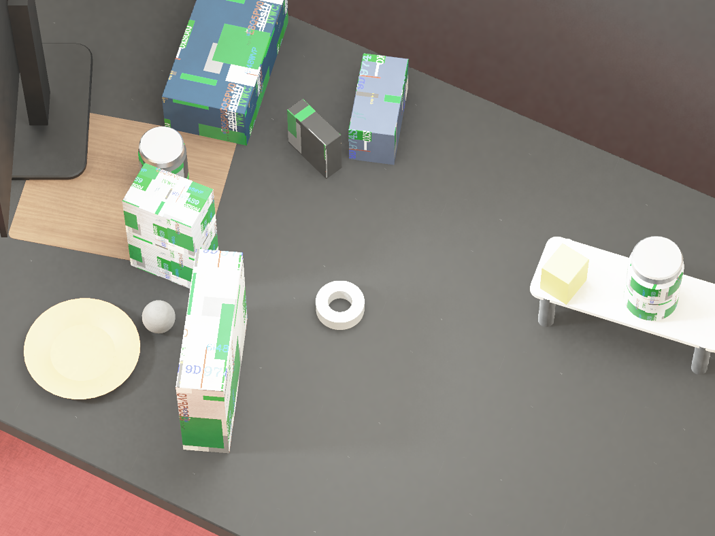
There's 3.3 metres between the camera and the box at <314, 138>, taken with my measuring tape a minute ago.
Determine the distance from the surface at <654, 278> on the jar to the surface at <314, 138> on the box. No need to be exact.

0.5 metres

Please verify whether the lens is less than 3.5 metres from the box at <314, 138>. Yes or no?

Yes

